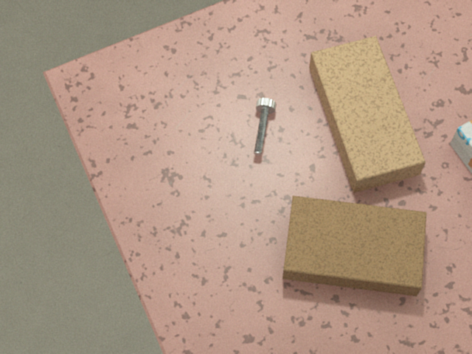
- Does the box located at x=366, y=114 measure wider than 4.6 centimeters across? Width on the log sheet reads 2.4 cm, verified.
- no
